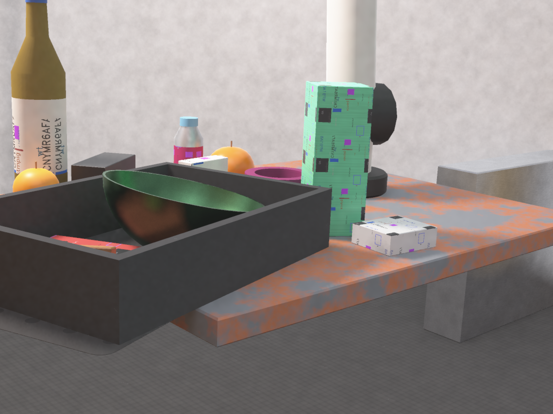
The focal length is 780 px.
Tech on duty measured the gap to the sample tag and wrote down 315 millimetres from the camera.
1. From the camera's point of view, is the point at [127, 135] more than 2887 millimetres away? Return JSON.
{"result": true}
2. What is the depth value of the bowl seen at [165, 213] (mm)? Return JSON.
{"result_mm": 810}
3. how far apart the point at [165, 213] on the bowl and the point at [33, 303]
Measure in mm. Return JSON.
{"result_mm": 167}
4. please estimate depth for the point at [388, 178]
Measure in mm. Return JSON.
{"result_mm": 1442}
